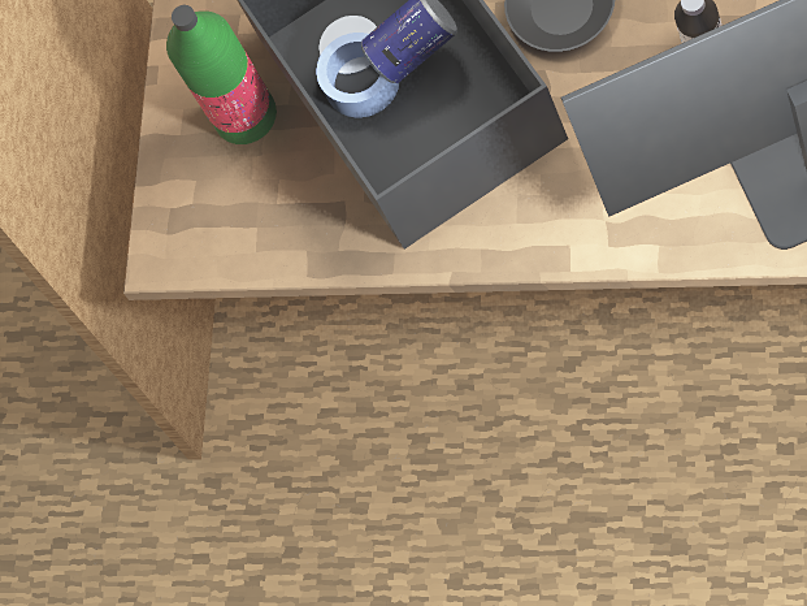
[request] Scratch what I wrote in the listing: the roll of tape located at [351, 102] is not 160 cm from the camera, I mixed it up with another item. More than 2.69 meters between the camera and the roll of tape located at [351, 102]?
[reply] Yes
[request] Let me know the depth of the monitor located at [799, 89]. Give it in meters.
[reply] 3.79 meters
